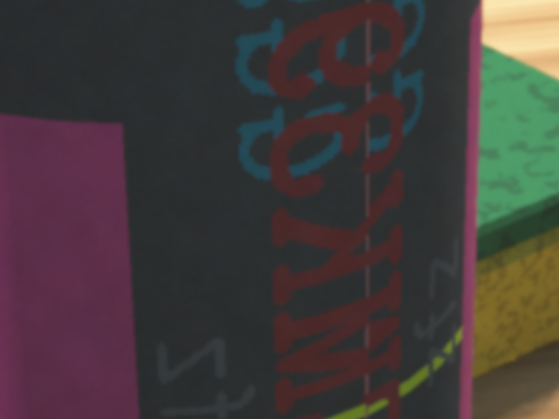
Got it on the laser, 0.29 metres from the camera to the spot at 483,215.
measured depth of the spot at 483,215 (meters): 0.29
